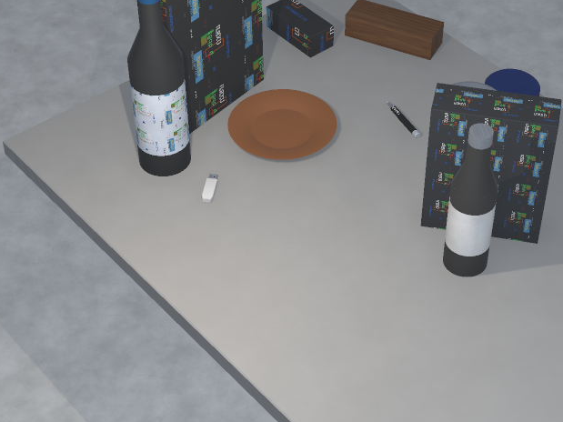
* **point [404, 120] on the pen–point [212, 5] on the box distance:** 0.3 meters
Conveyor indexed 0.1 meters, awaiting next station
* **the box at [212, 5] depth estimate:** 1.8 meters
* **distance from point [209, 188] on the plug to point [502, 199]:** 0.4 meters
